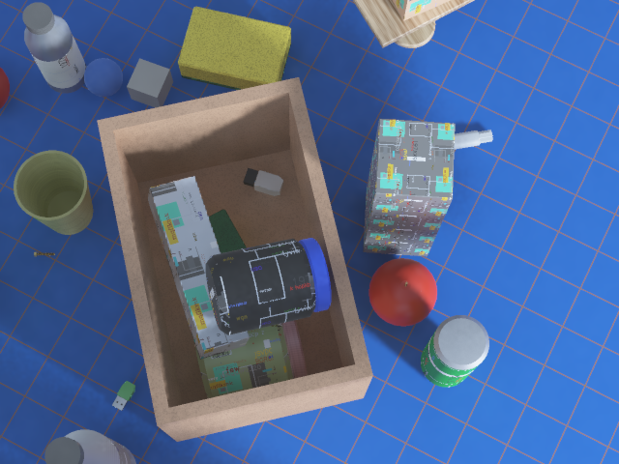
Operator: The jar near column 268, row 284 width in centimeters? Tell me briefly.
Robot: For the jar near column 268, row 284, the width is 7.3 centimeters.
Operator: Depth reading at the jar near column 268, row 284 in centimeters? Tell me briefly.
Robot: The camera sees the jar near column 268, row 284 at a depth of 102.5 centimeters.
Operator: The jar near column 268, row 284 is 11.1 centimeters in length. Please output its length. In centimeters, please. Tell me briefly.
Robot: Along its longest axis, the jar near column 268, row 284 measures 11.1 centimeters.
